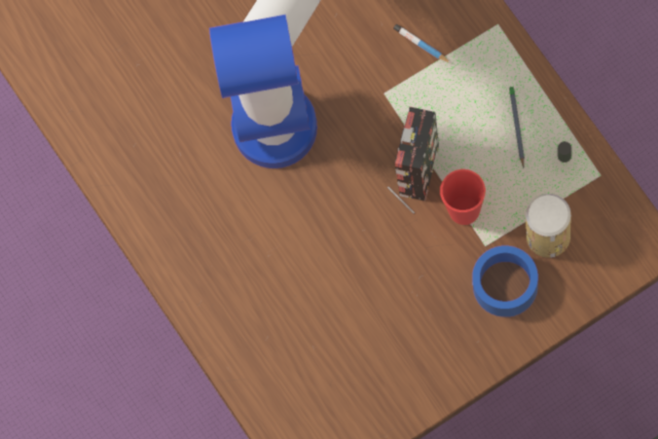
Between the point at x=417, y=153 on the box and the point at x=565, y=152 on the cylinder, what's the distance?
about 26 centimetres
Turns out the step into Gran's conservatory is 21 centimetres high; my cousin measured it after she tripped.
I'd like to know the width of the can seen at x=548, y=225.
about 6 centimetres
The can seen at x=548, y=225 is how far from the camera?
about 513 centimetres
